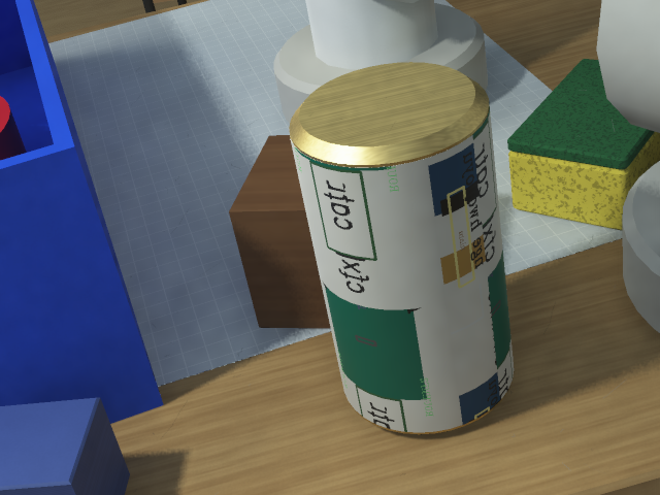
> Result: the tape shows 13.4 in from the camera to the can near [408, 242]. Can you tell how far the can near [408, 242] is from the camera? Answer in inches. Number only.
13.4
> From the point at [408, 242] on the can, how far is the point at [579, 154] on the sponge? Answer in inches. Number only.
6.1
